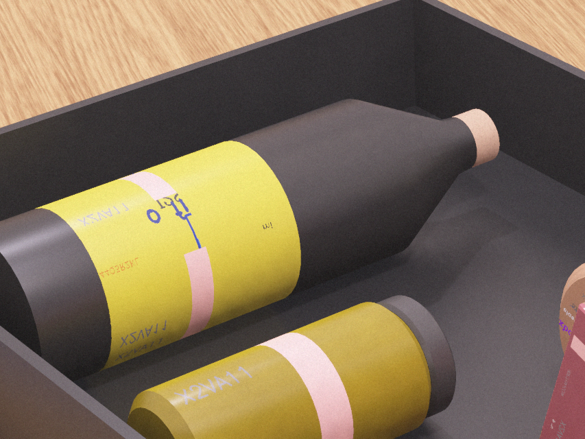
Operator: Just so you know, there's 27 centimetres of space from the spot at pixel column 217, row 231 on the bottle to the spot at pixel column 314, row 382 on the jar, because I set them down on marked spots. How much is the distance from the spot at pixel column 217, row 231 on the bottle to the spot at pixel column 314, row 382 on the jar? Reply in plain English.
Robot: 27 centimetres
